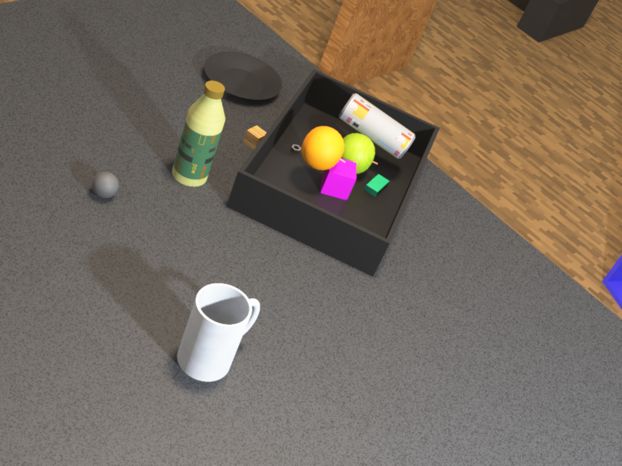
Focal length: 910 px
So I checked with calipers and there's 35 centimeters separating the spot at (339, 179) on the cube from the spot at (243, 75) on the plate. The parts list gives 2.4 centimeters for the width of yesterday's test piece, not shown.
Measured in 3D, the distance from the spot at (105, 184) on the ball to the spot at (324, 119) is 52 centimeters.
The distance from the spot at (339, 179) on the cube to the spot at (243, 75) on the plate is 35 centimeters.
